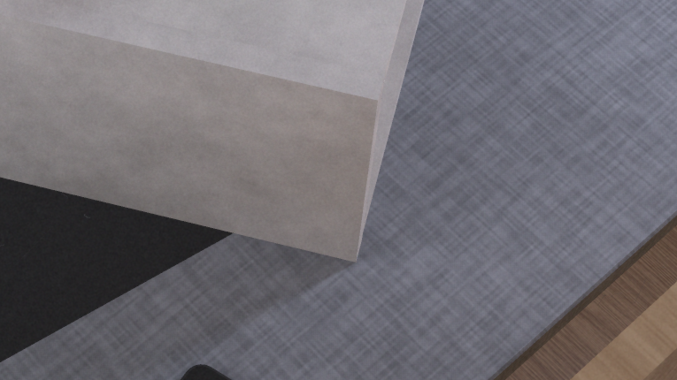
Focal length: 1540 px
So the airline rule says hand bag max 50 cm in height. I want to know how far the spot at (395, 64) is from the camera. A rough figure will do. 103 cm.
